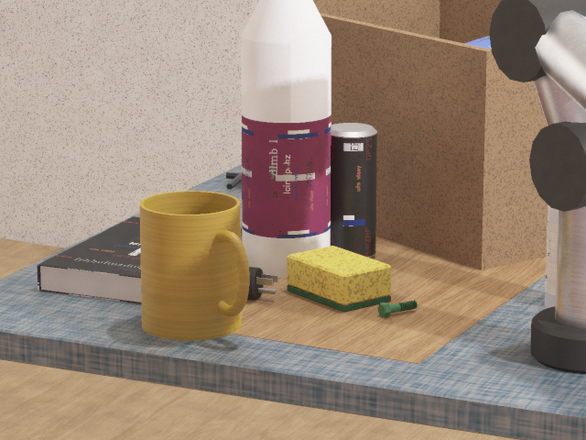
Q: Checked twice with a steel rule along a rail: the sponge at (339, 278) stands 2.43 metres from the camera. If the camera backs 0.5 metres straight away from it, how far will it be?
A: 2.93 metres
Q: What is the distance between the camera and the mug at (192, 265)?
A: 2.31 metres
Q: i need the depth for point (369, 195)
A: 2.62 metres
